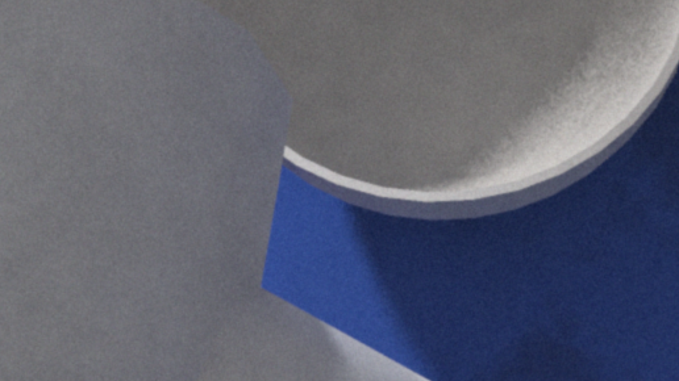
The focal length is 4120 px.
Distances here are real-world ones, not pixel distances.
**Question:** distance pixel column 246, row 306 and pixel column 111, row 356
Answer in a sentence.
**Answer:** The segment joining pixel column 246, row 306 and pixel column 111, row 356 has a length of 40 mm.

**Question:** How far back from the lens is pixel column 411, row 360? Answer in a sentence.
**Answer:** The camera is separated from pixel column 411, row 360 by 1216 mm.

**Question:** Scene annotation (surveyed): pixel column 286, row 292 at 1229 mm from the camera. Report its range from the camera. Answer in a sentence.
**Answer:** Seen from the camera, pixel column 286, row 292 lies at a depth of 1229 mm.

